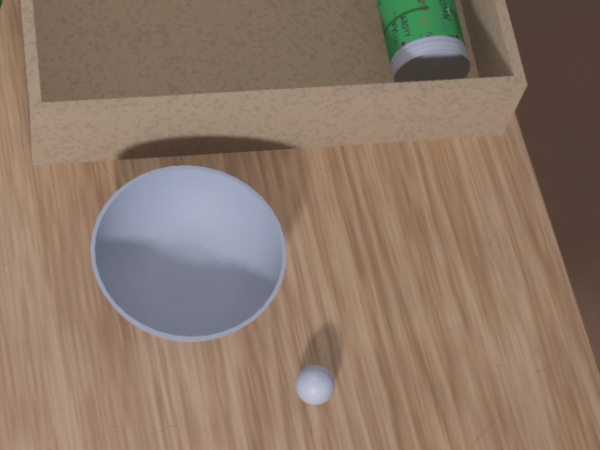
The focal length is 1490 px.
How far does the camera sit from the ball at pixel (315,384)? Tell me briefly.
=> The camera sees the ball at pixel (315,384) at a depth of 41.9 inches.
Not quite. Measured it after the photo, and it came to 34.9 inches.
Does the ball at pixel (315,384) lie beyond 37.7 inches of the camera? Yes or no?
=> no
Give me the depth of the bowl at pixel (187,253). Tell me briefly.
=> The bowl at pixel (187,253) sits 36.9 inches from the camera.
